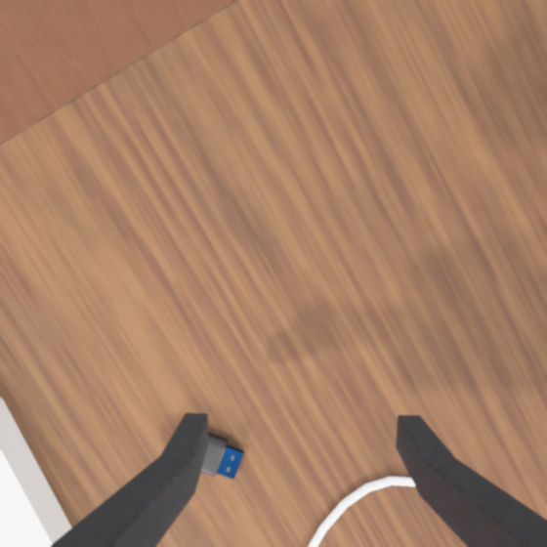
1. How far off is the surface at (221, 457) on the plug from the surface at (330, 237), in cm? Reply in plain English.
The direct distance between the surface at (221, 457) on the plug and the surface at (330, 237) works out to 11.4 cm.
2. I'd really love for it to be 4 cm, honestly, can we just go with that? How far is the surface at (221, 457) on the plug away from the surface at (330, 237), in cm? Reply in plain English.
Measured point to point, the surface at (221, 457) on the plug and the surface at (330, 237) are 11.4 cm apart.
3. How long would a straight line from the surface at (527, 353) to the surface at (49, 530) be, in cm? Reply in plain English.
The direct distance between the surface at (527, 353) and the surface at (49, 530) works out to 23.7 cm.
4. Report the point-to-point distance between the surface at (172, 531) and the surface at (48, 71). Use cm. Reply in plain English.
The distance from the surface at (172, 531) to the surface at (48, 71) is 88.6 cm.
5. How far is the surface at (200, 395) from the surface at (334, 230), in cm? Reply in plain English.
The straight-line distance between the surface at (200, 395) and the surface at (334, 230) is 10 cm.
